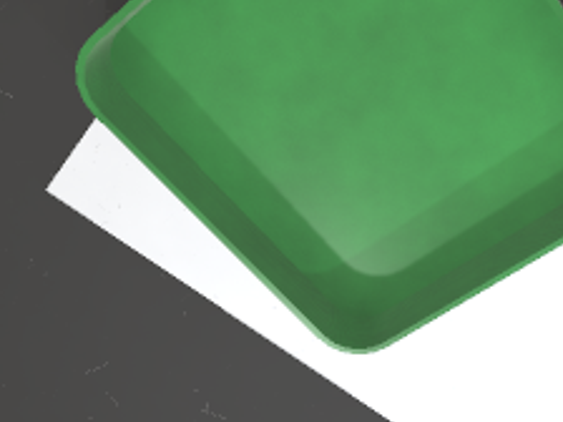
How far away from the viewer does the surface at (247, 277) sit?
roughly 20.6 in
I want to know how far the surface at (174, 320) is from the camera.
roughly 21.8 in
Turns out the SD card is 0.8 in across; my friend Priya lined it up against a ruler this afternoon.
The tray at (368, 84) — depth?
roughly 17.2 in
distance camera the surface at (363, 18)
roughly 16.5 in
